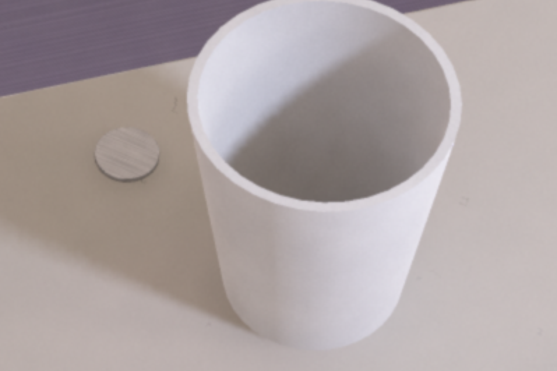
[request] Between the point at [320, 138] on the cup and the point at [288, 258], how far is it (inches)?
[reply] The straight-line distance between the point at [320, 138] on the cup and the point at [288, 258] is 2.6 in.
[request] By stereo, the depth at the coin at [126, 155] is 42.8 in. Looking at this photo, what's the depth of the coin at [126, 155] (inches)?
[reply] Along the camera's viewing axis, the coin at [126, 155] is 42.8 in out.
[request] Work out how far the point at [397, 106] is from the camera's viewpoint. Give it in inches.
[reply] The distance between the lens and the point at [397, 106] is 40.7 in.
